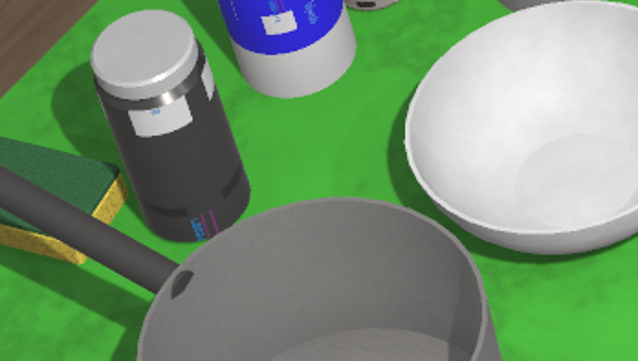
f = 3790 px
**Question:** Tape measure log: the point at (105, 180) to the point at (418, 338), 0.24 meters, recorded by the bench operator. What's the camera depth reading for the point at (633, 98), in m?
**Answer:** It's 2.32 meters away.

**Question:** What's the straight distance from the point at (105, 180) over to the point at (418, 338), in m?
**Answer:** That's given as 0.24 meters.

